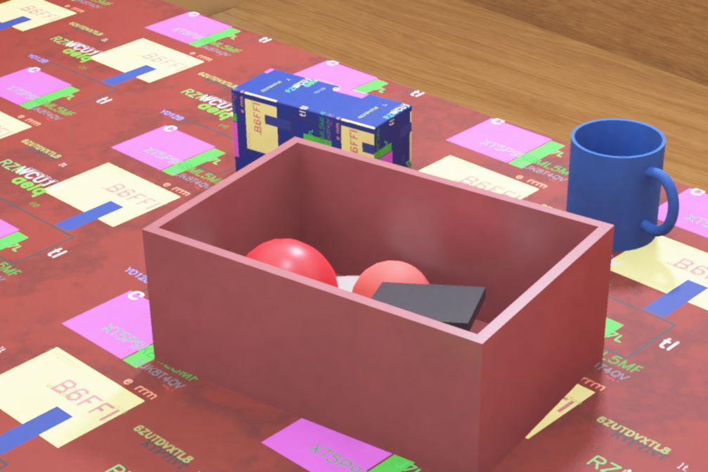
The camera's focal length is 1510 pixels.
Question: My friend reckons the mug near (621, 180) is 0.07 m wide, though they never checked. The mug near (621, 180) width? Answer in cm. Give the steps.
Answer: Distance ≈ 132.7 cm
Endpoints: (567, 185), (675, 185)
Size in pixels = 675 - 567 = 108 px
True size = distance · size in pixels / focal length = 132.7 · 108 / 1510 = 9.5 cm
